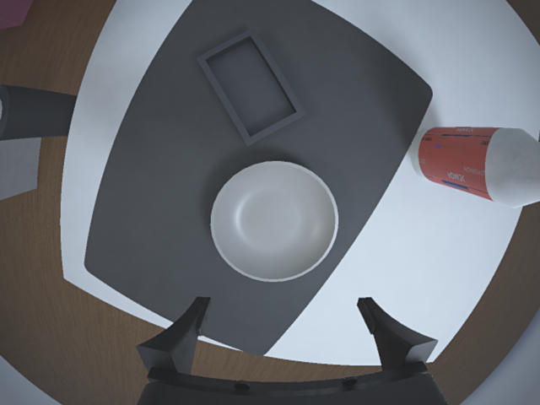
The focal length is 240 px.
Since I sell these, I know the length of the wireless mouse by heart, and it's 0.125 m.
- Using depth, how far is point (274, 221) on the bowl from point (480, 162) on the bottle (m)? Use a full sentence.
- The segment joining point (274, 221) on the bowl and point (480, 162) on the bottle has a length of 0.195 m.
